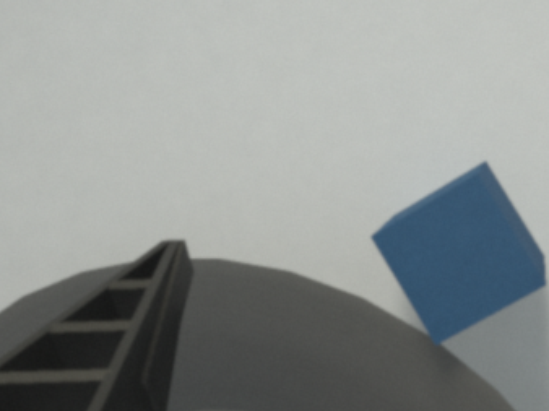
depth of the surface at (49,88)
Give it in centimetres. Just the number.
17.9
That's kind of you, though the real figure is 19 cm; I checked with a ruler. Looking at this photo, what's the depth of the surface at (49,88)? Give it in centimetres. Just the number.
19
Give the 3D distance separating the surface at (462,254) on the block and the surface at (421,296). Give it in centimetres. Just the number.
1.1
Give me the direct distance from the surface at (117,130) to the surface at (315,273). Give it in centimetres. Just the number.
5.8
